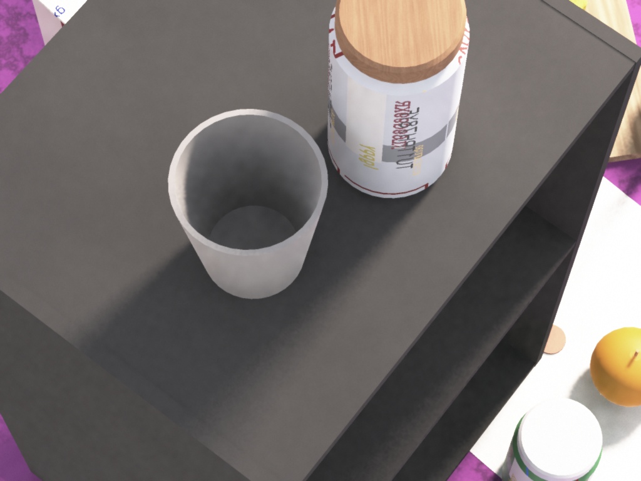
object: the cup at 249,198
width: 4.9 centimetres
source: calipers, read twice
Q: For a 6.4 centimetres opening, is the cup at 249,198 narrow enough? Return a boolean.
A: True
